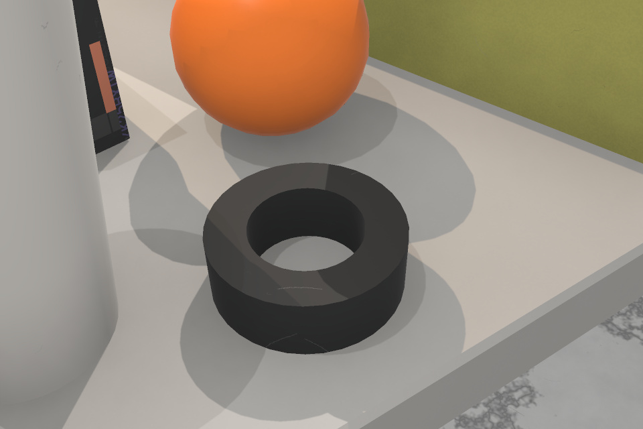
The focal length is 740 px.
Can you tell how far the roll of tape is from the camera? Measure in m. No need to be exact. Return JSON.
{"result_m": 0.18}
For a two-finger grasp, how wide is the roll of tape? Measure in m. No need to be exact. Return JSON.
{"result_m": 0.05}
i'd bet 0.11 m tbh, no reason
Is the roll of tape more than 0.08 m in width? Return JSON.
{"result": false}
